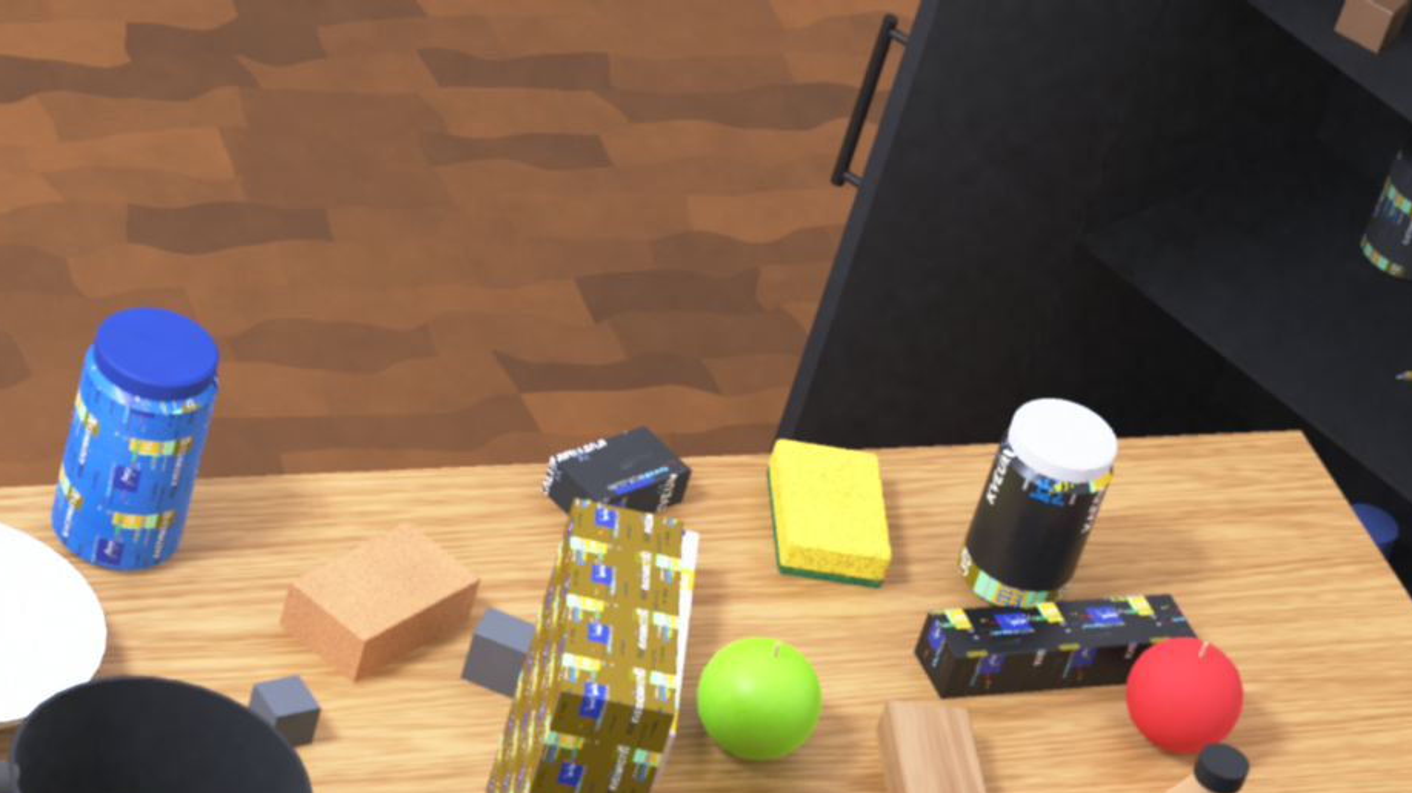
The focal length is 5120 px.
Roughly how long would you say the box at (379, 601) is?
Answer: 0.11 meters.
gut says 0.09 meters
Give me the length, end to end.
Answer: 0.11 meters.
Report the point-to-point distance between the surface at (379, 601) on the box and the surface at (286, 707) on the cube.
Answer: 0.12 meters.
